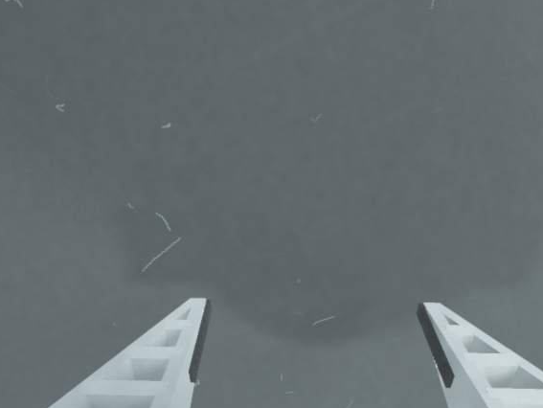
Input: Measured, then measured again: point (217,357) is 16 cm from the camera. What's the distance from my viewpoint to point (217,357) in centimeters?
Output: 16 cm.
